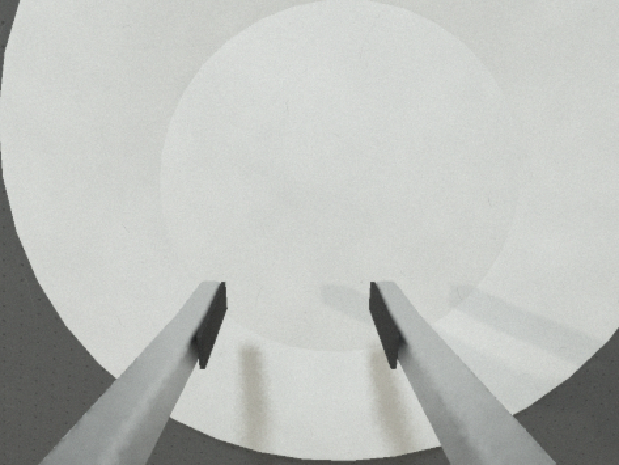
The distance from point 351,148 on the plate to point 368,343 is 10 cm.
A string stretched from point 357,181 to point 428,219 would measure 4 cm.
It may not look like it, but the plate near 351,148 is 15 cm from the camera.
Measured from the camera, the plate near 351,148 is 15 cm away.
